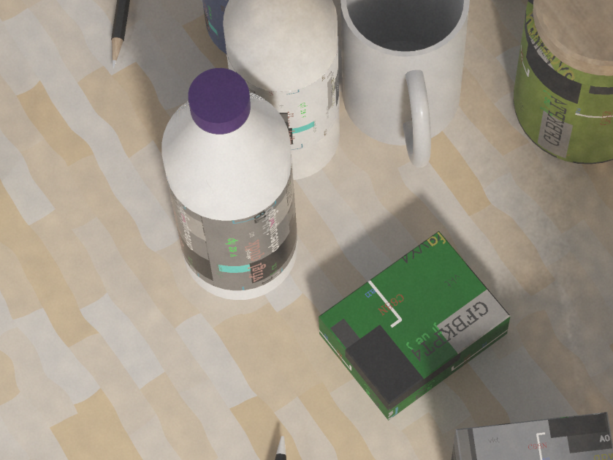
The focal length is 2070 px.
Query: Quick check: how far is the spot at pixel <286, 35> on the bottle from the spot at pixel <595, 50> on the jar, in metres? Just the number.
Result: 0.166
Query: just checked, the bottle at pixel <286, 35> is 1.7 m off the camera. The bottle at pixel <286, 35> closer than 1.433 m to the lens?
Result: no
